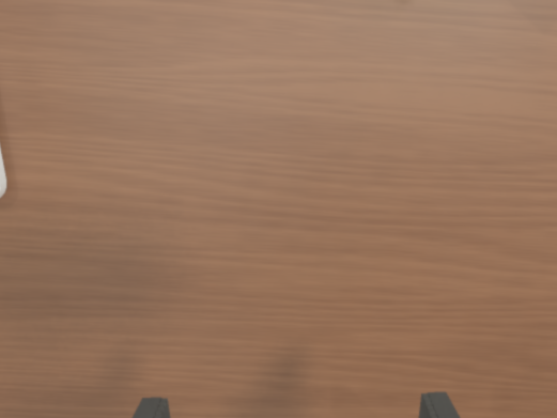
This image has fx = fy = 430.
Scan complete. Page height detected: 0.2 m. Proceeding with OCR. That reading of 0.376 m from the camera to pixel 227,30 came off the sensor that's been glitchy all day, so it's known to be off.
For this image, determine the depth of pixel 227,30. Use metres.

The scene depth at pixel 227,30 is 0.176 m.

